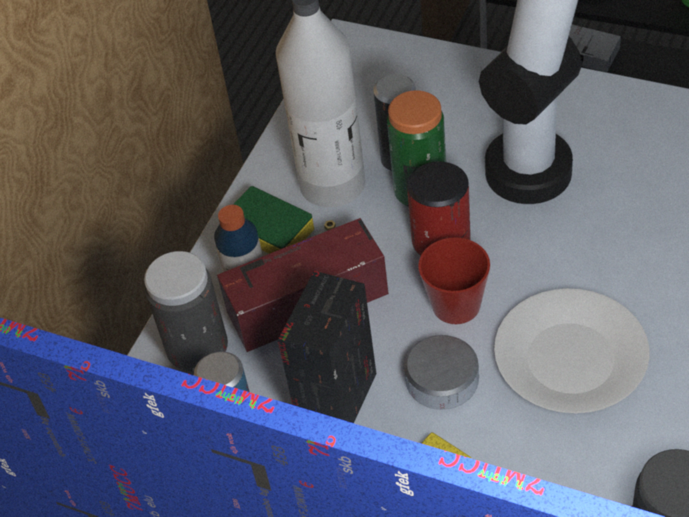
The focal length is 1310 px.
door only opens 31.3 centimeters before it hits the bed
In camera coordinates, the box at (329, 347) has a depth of 135.4 centimeters.
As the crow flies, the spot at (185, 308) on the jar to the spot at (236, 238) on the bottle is 13.4 centimeters.
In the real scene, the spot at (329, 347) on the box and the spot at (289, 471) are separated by 50 centimeters, point to point.
